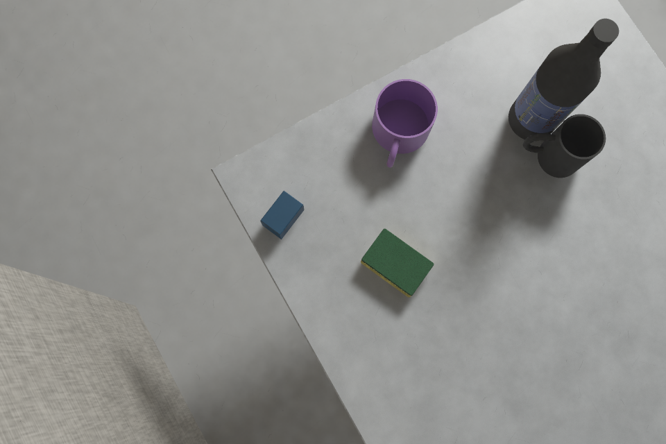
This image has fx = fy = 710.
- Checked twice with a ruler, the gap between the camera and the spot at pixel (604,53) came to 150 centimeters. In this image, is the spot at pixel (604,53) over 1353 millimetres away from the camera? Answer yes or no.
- yes
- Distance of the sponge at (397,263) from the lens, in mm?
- It's 1363 millimetres away.
